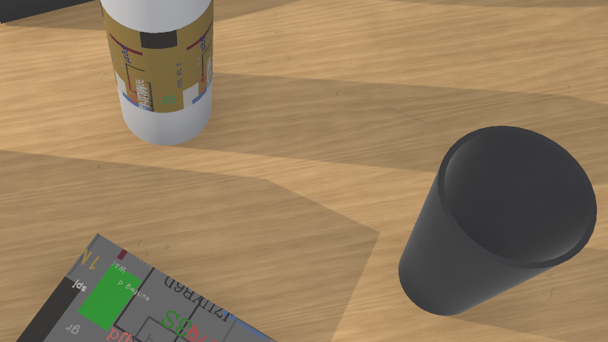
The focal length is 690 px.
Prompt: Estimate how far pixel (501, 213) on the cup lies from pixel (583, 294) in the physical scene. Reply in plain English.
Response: The Euclidean distance from pixel (501, 213) on the cup to pixel (583, 294) measures 8.8 cm.

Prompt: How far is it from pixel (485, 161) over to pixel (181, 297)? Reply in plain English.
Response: The straight-line distance between pixel (485, 161) and pixel (181, 297) is 17.7 cm.

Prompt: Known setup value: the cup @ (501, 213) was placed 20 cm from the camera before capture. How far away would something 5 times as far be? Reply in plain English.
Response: Going by the figure you gave, it's 100 cm.

